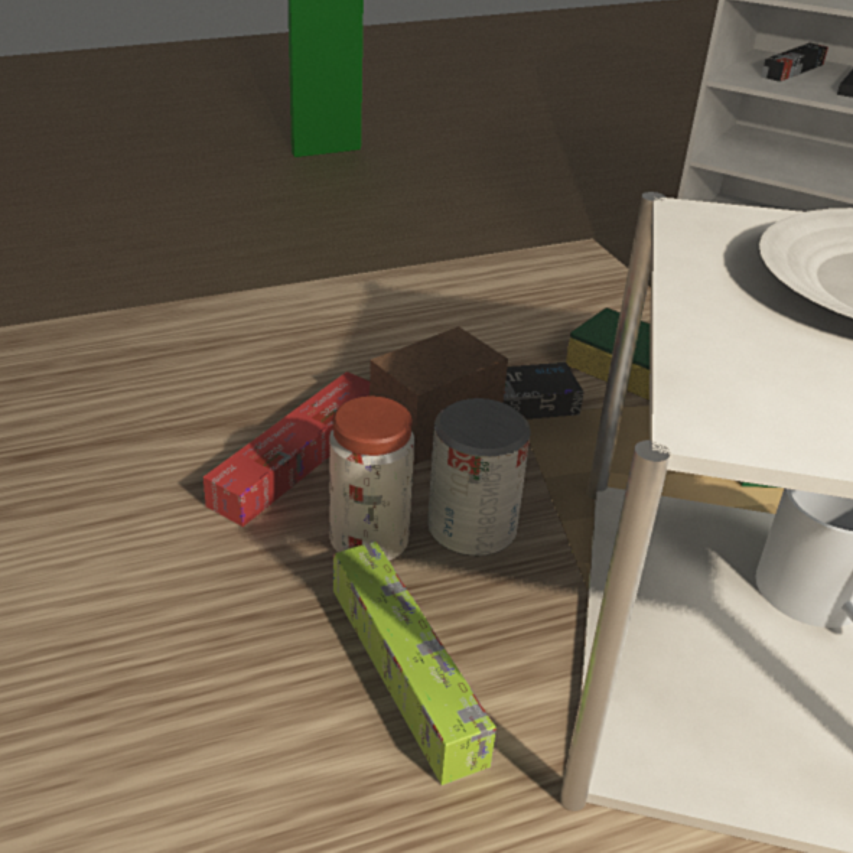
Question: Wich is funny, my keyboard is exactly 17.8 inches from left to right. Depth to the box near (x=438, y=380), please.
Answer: 34.8 inches

